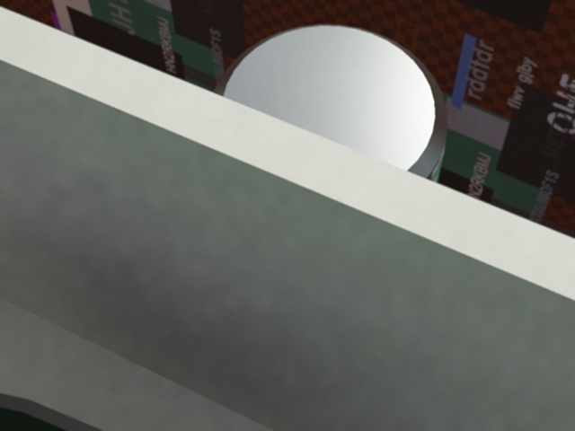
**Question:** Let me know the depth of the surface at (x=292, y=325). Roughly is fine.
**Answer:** Approx. 0.27 m

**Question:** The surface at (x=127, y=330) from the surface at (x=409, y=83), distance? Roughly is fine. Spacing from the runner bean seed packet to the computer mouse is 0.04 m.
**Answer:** Approx. 0.13 m

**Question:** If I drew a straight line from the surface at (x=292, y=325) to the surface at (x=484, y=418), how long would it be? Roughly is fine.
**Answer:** Approx. 0.06 m

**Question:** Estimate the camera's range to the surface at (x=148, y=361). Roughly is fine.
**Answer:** Approx. 0.36 m

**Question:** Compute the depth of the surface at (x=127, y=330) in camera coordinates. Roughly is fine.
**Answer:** Approx. 0.34 m

